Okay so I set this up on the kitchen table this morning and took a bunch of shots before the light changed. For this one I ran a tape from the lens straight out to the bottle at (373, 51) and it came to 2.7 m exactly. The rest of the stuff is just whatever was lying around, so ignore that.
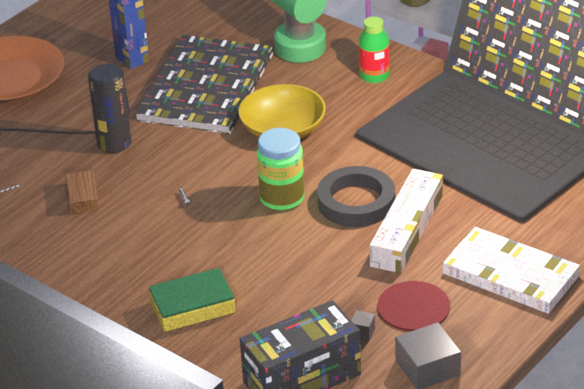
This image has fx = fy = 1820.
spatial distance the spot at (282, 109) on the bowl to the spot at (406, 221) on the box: 0.35 m
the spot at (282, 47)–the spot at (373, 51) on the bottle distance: 0.16 m
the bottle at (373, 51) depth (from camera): 2.7 m
